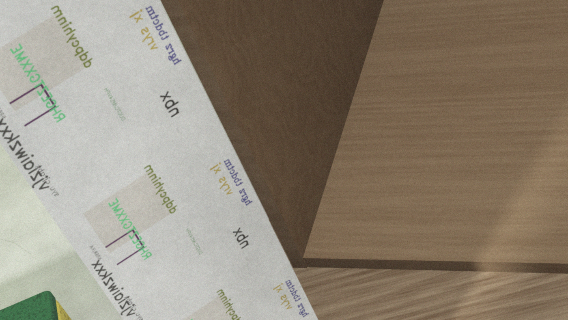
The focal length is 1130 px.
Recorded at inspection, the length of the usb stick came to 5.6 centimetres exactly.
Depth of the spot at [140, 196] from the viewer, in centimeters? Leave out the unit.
31.9
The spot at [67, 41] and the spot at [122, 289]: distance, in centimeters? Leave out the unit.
8.5
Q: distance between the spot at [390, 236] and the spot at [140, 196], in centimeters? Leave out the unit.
20.2
